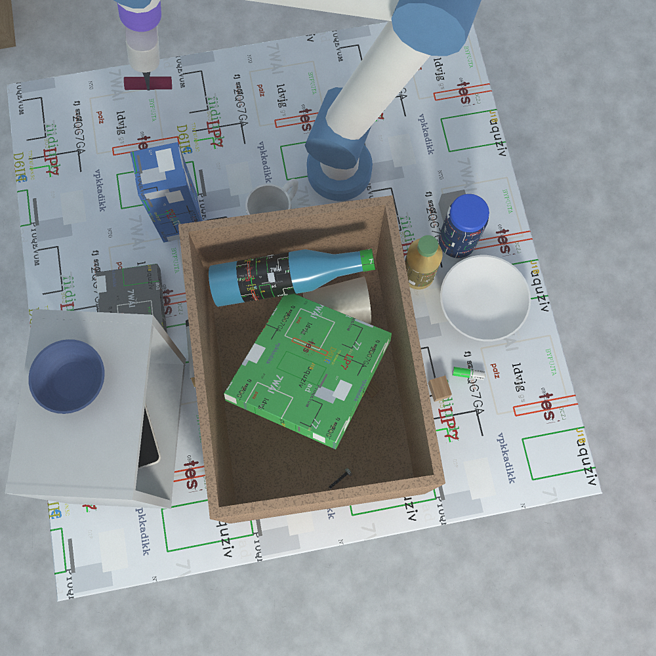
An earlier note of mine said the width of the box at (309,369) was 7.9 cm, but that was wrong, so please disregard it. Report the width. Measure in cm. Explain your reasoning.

Depth ~ 109.7 cm
Edge pixels: (256, 340), (363, 394)
Size in the image = sqrt((363 - 256)**2 + (394 - 340)**2) = 120 px
Focal length ~ 800 px
True size = depth * size in the image / focal length = 109.7 * 120 / 800 = 16.5 cm
